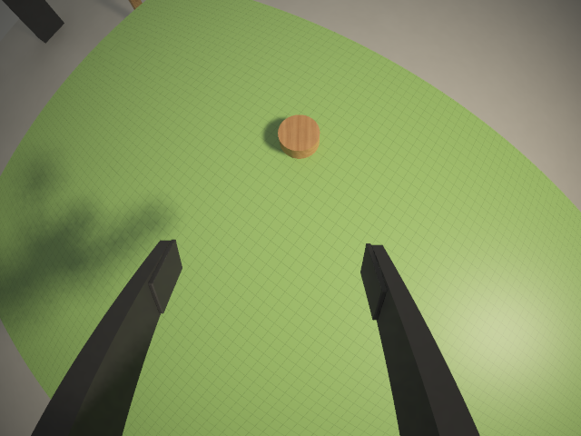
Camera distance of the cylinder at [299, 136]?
In camera coordinates, the cylinder at [299, 136] has a depth of 31.8 cm.
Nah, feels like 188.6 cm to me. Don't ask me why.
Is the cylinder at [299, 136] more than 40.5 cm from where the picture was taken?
no
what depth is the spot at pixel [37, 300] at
The camera is separated from the spot at pixel [37, 300] by 32.1 cm.
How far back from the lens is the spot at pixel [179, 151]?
The camera sees the spot at pixel [179, 151] at a depth of 34.9 cm.
